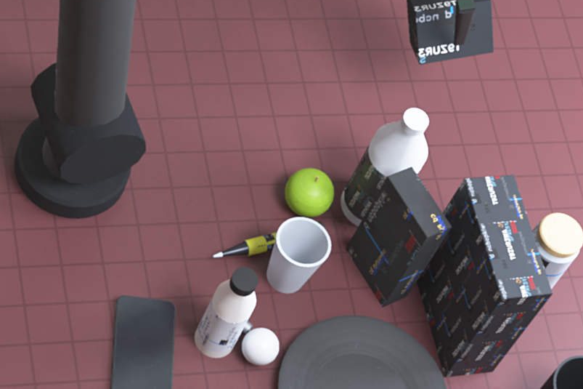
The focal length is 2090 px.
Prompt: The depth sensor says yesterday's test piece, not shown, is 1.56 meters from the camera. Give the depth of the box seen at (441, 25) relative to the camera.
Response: About 2.5 meters

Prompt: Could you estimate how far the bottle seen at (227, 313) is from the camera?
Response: About 2.33 meters

